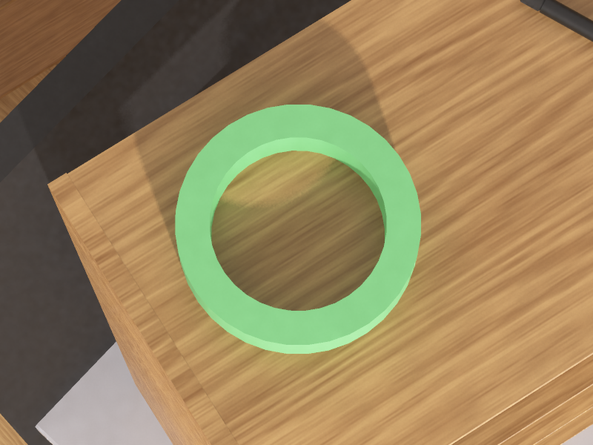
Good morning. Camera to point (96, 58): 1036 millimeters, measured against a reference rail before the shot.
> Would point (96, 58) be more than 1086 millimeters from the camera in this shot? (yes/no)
no
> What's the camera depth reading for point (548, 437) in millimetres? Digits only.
1495
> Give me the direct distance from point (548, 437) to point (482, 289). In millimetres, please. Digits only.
548
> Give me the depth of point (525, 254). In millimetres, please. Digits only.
966
